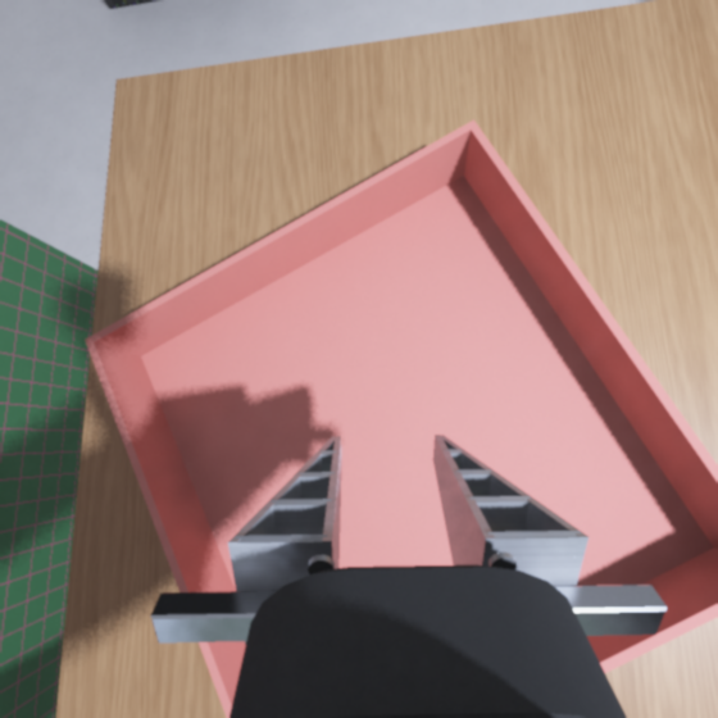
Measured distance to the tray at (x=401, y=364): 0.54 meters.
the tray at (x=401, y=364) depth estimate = 0.54 meters
